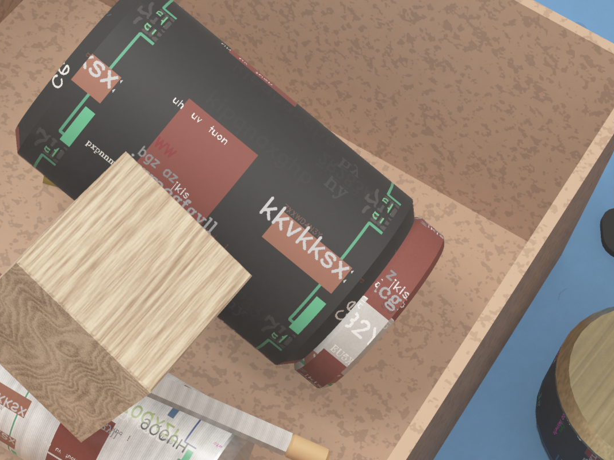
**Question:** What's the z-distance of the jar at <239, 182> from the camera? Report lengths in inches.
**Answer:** 28.9 inches.

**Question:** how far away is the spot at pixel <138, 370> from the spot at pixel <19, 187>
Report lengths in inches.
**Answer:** 7.6 inches.

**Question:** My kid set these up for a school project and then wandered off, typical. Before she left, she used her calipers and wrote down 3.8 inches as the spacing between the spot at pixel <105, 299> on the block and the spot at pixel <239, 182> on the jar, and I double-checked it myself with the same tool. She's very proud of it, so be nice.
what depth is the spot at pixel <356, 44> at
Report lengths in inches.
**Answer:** 33.4 inches.

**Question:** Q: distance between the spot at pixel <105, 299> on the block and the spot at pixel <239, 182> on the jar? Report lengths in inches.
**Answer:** 3.8 inches.

